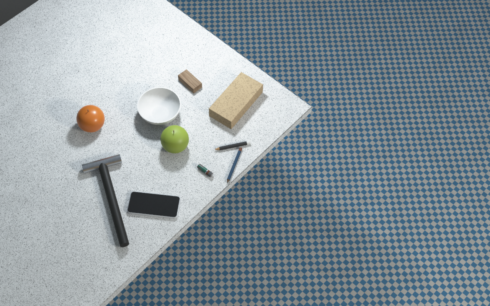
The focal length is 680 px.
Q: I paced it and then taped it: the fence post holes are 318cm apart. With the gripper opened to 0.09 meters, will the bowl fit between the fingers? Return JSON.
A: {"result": false}
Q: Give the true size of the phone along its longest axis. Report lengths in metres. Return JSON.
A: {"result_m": 0.14}
